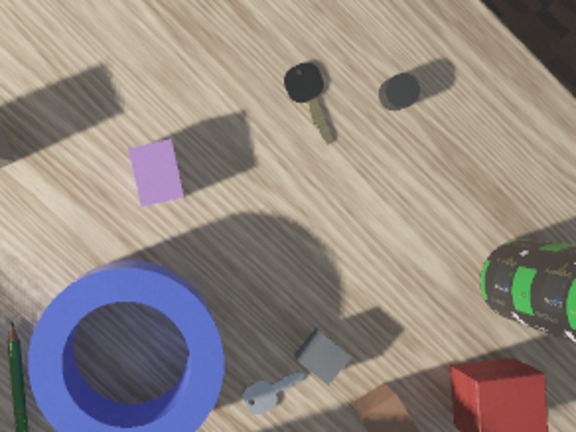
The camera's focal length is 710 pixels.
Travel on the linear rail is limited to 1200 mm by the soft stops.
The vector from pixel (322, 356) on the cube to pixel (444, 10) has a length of 229 mm.
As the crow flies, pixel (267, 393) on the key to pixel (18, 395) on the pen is 162 mm.
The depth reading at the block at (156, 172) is 421 mm.
